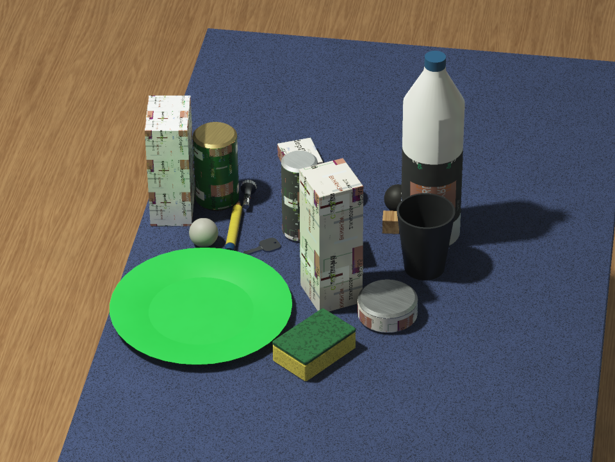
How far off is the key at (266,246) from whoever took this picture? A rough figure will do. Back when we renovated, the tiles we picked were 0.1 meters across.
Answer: 3.6 meters
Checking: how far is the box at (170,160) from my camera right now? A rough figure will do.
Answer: 3.6 meters
